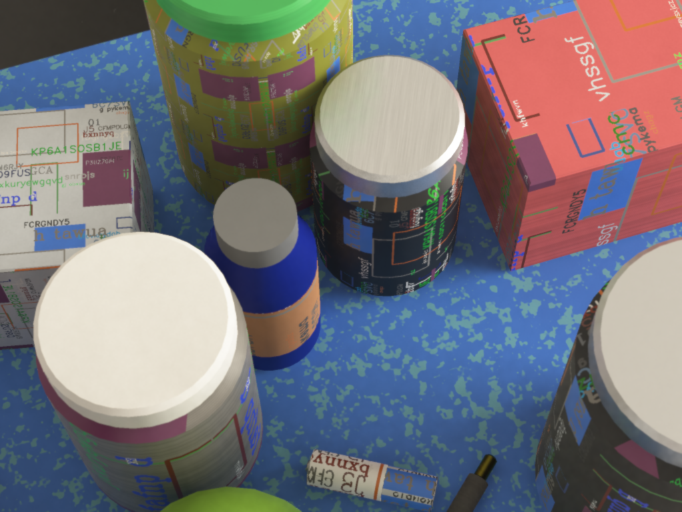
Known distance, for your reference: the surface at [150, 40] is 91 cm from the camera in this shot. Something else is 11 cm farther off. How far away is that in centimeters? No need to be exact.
102

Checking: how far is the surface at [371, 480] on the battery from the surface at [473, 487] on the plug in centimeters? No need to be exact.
6

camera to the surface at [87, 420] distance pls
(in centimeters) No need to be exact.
65

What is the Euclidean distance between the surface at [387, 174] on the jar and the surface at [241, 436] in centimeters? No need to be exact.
15

